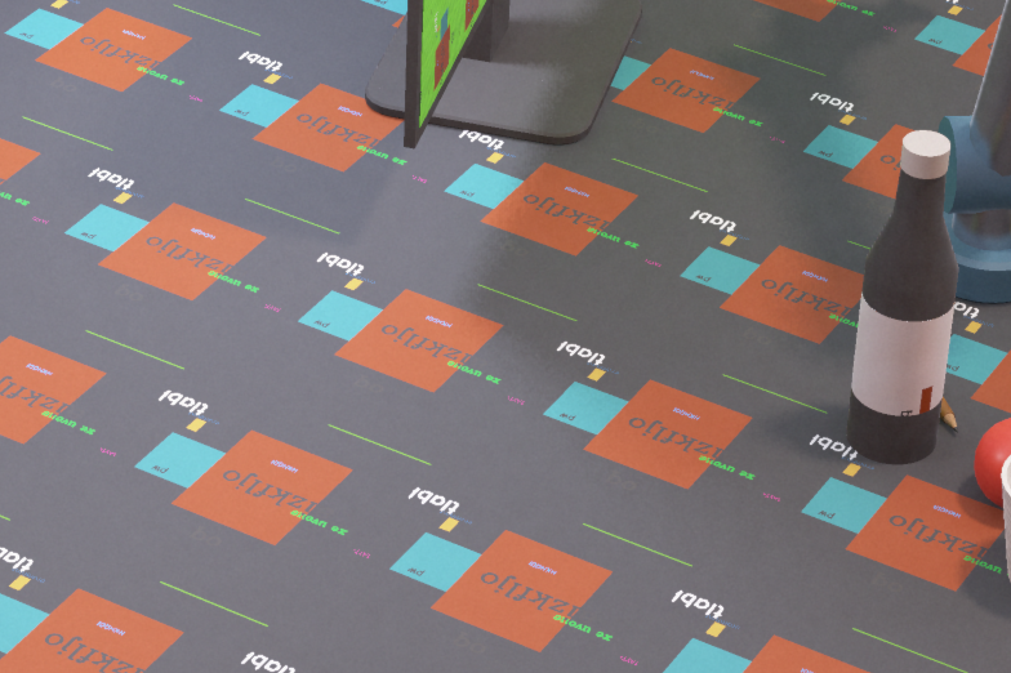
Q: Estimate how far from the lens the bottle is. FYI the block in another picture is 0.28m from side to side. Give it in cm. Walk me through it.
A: True size ≈ 5.9 cm
Endpoints: (861, 291), (953, 302)
Apparent size = √((953 − 861)² + (302 − 291)²) = 93 px
Focal length ≈ 3850 px
Depth = focal length × true size / apparent size = 3850 × 5.9 / 93 = 244.2 cm
